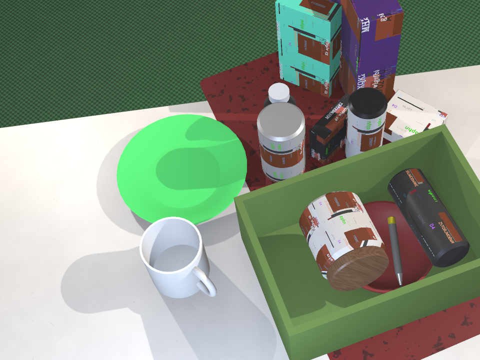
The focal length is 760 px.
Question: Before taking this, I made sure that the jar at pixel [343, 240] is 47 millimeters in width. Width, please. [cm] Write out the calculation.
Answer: Real size ≈ 4.7 cm (from the question)
Answer: 4.7 cm
